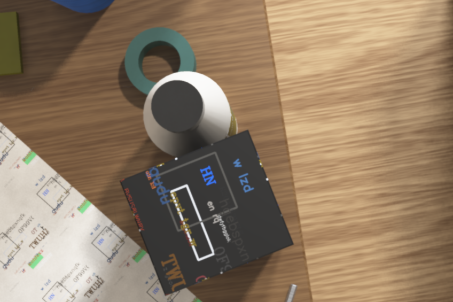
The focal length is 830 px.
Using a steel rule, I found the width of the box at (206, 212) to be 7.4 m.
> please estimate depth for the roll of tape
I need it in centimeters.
The roll of tape sits about 62.4 centimeters away.
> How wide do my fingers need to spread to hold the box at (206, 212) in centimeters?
Roughly 7.4 centimeters. The 7.4 m figure must have the wrong number or unit.
